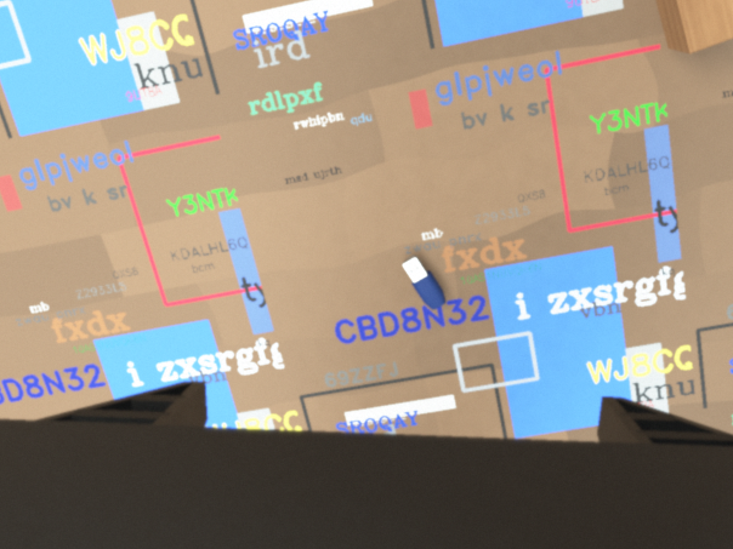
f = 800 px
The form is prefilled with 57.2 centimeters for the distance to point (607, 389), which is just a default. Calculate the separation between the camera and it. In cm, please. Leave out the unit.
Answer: 45
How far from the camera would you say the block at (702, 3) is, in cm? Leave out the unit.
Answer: 34.5
